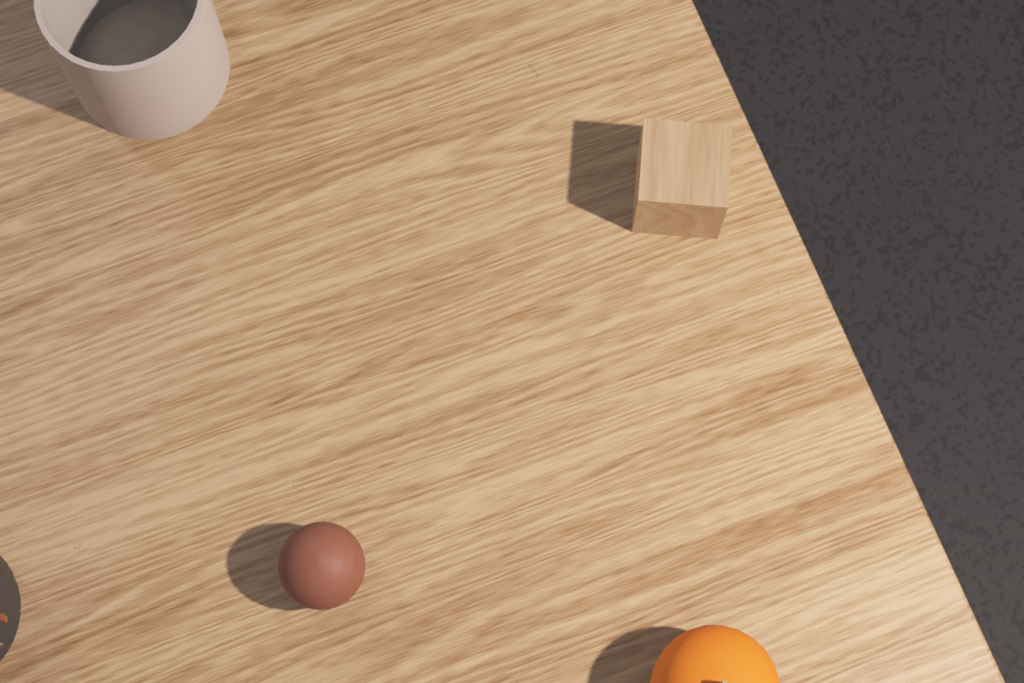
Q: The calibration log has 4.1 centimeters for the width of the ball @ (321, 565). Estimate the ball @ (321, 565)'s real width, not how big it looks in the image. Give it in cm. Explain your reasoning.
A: Actual size = 4.1 cm (from the question)
No estimate is needed, so the answer is 4.1 cm.
